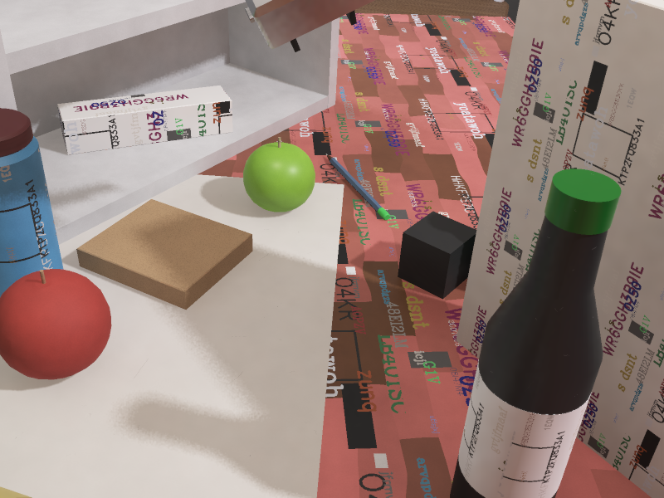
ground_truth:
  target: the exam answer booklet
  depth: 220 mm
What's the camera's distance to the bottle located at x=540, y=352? I'd say 358 mm.
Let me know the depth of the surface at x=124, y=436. Looks like 495 mm.
